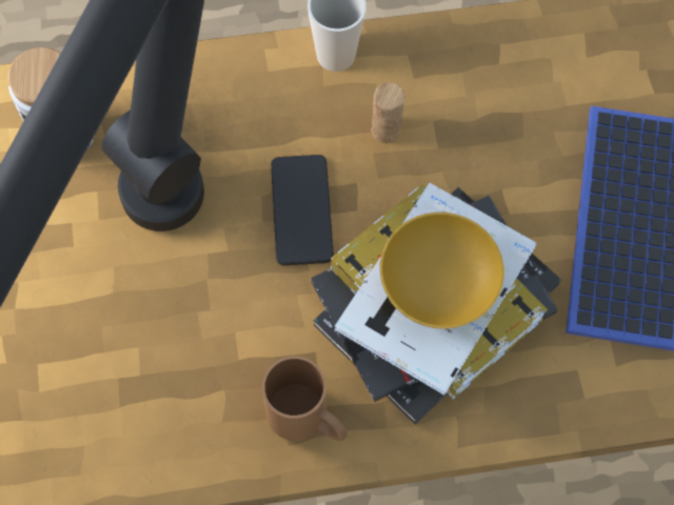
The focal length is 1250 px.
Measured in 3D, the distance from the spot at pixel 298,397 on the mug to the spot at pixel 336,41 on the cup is 43.1 cm.
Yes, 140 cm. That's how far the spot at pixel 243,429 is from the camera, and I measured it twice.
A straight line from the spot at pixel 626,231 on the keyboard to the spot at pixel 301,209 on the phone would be 38.6 cm long.
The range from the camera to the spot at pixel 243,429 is 140 cm.
